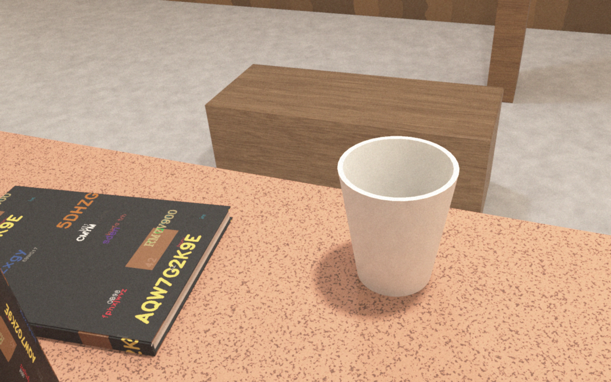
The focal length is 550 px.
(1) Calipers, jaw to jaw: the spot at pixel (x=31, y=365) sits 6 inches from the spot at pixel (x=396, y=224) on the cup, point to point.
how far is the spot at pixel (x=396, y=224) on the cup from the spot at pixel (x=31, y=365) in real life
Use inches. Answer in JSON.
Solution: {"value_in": 6}
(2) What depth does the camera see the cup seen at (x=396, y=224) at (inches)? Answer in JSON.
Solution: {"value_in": 10}
